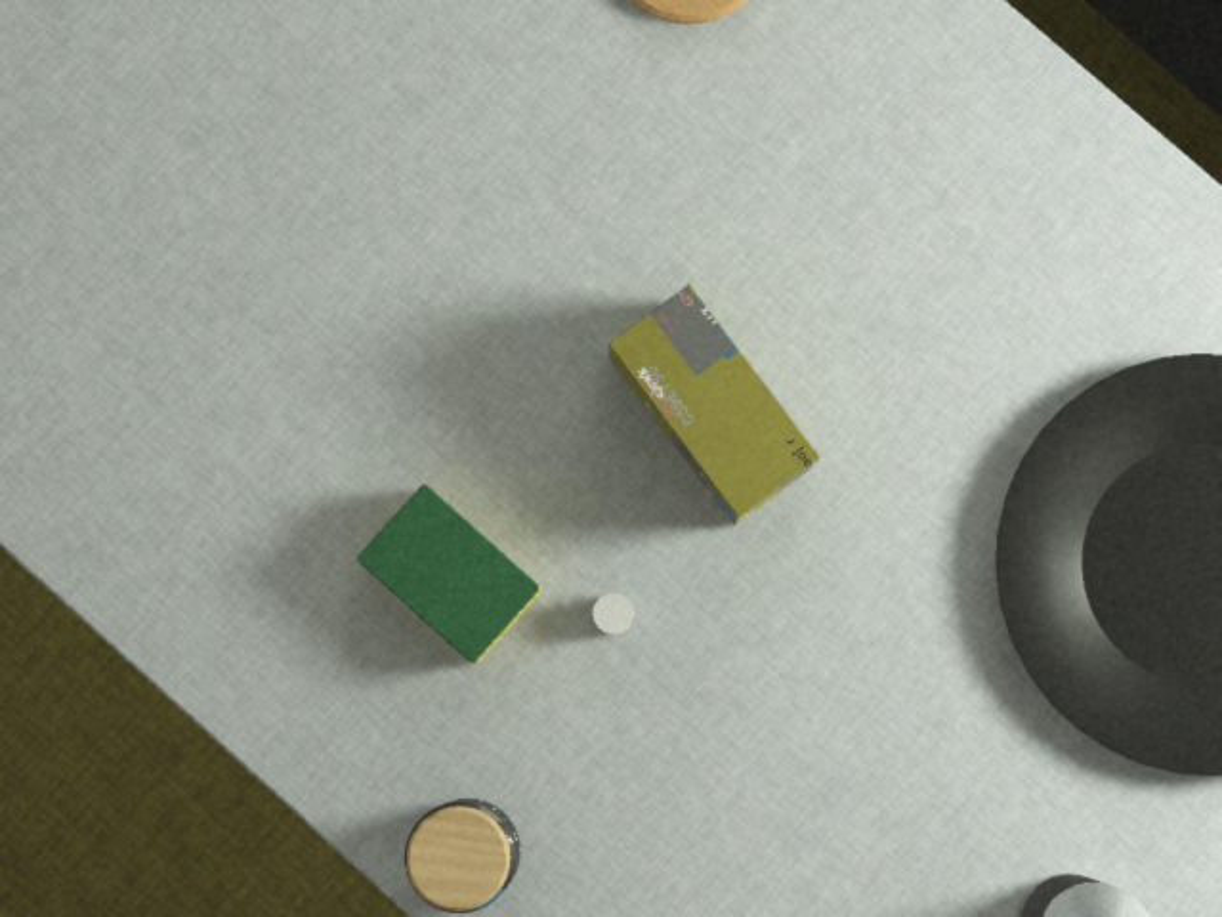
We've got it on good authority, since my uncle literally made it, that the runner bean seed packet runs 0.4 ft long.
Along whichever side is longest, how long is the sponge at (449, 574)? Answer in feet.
0.3 ft

